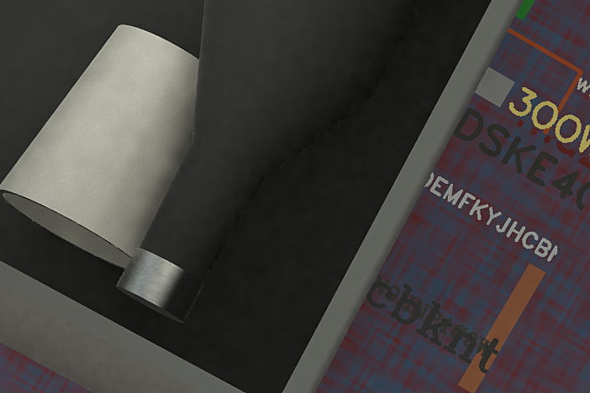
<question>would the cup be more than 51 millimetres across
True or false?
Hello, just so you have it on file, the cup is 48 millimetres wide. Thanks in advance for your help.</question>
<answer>false</answer>
